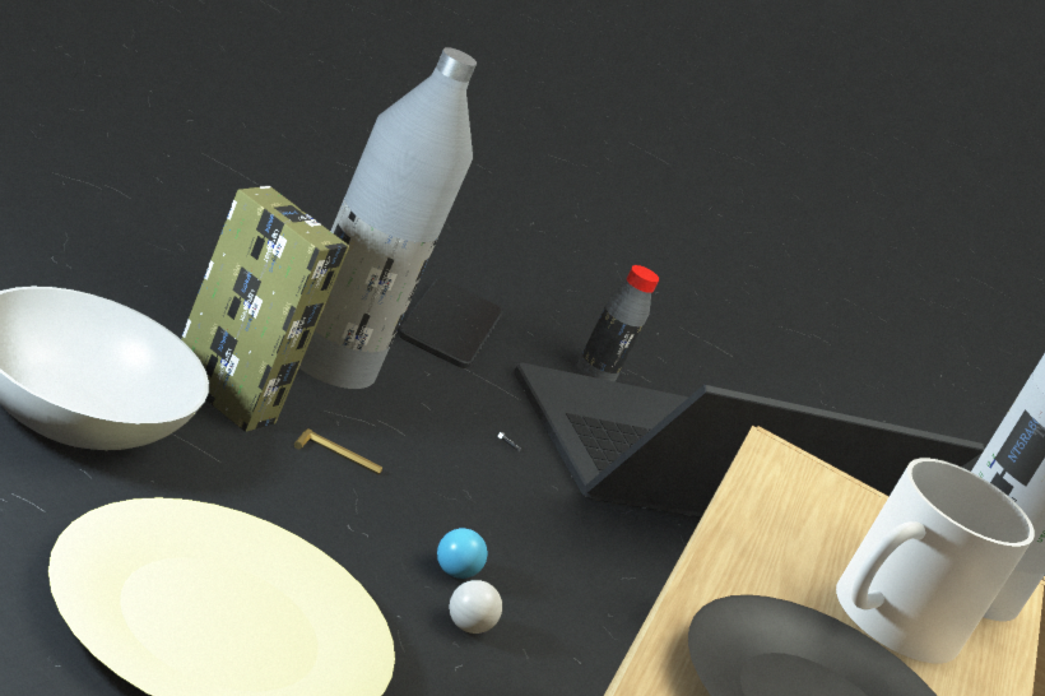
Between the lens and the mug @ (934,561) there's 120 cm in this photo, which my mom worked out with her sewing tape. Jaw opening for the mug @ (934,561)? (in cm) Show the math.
Depth = 120.0 cm (from the question)
Opposite edges: (873, 523), (993, 600)
Size in pixels = √((993 - 873)² + (600 - 523)²) = 143 px
Focal length ≈ 1930 px
Physical size = depth · size in pixels / focal length = 120.0 · 143 / 1930 = 8.9 cm
